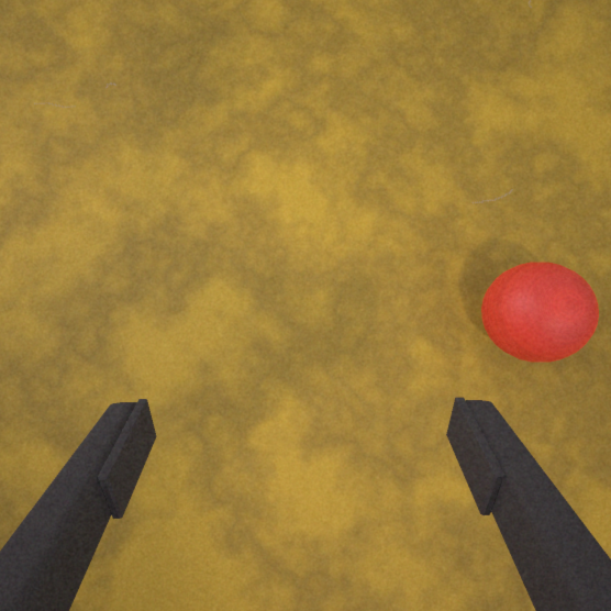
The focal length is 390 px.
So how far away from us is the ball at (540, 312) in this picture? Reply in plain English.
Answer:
About 137 mm from the camera.
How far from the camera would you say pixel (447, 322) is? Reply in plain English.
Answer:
175 mm.
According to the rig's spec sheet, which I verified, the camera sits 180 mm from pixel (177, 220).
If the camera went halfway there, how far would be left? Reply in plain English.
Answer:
It works out to 90 mm.
